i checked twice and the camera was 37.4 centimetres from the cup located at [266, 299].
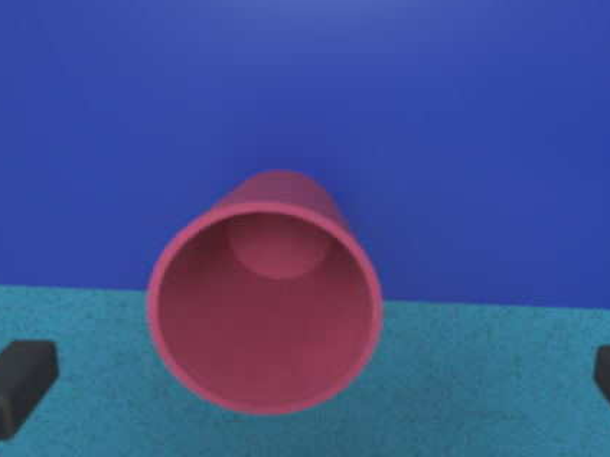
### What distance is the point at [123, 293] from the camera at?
40.7 centimetres

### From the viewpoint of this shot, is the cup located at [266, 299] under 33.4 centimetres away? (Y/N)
N

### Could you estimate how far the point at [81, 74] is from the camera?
36.5 centimetres

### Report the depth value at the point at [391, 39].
35.5 centimetres

